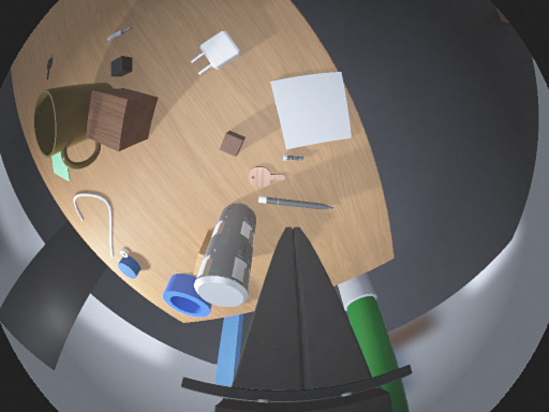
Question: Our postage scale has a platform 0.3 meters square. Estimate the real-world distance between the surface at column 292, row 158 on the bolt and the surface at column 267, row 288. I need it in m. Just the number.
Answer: 0.163

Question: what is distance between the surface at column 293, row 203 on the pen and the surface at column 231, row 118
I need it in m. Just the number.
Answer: 0.136

